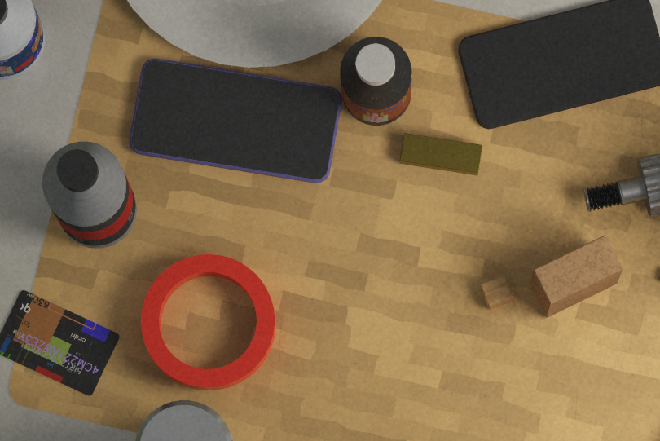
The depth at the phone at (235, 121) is 316 cm.
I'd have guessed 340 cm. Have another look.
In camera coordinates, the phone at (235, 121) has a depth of 316 cm.
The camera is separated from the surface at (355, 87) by 307 cm.
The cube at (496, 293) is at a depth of 312 cm.
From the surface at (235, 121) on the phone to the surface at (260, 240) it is 10 cm.
